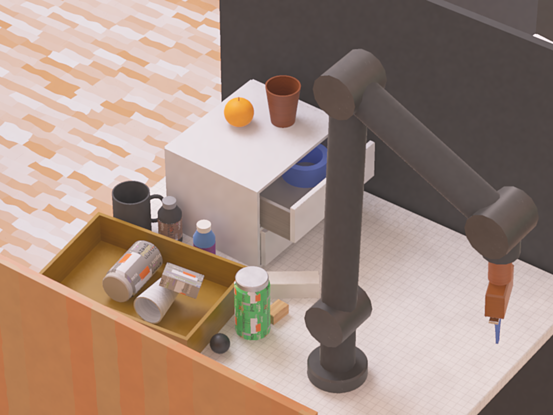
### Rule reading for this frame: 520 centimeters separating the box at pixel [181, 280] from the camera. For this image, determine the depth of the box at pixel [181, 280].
You said it's 520 centimeters.

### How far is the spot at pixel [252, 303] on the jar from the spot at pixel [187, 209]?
Straight line: 38 centimeters.

